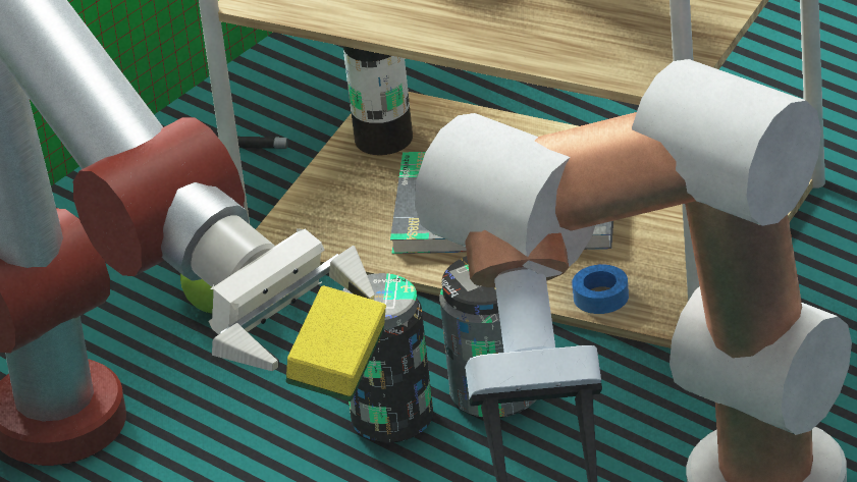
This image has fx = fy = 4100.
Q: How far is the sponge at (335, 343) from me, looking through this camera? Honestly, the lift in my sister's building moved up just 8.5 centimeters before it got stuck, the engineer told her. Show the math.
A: Actual size: about 6.1 cm
Opposite edges: (302, 328), (370, 359)
Apparent size = sqrt((370 - 302)^2 + (359 - 328)^2) = 75 px
Distance = focal length * actual size / apparent size = 4100 * 6.1 / 75 = 333.5 cm
